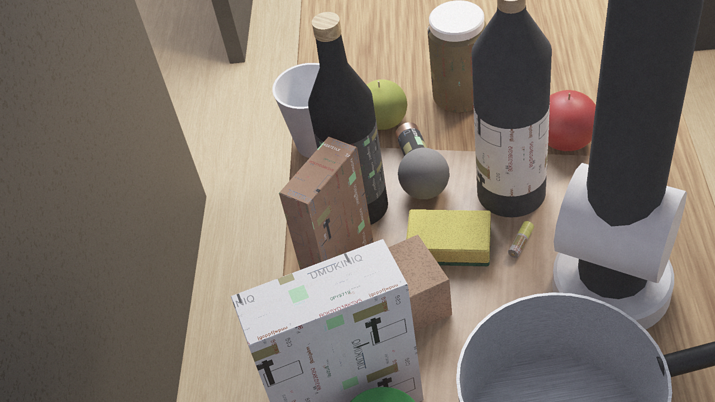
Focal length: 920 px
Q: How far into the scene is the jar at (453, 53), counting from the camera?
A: approximately 121.7 centimeters
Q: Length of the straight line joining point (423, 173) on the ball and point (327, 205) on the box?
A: approximately 18.6 centimeters
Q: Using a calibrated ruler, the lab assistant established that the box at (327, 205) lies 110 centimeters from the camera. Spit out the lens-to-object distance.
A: 110 centimeters
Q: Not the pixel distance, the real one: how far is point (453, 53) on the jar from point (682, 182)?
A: approximately 36.5 centimeters
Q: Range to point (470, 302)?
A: approximately 117.9 centimeters
